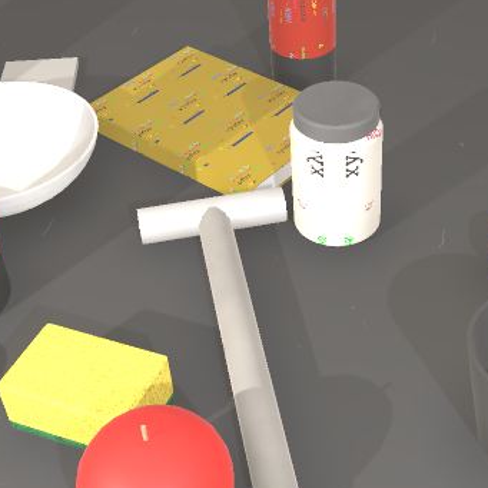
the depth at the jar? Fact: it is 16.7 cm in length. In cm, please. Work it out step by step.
True size ~ 16.7 cm (from the question)
Opposite edges: (336, 80), (336, 245)
Size in pixels = 245 - 80 = 165 px
Focal length ~ 940 px
Distance = focal length * true size / size in pixels = 940 * 16.7 / 165 = 95.1 cm
